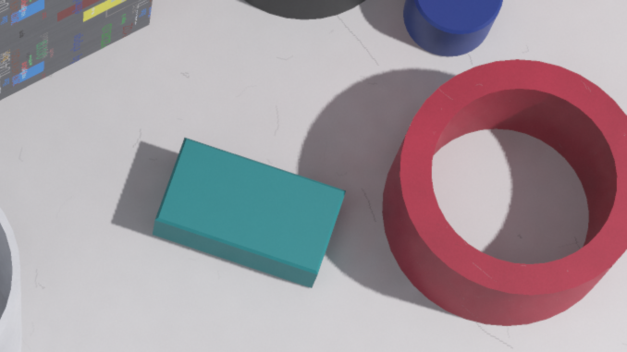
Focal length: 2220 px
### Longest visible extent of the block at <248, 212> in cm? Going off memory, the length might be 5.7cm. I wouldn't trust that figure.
I make the block at <248, 212> about 7.1cm.

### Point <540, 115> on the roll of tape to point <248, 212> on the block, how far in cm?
They're about 13.2cm apart.

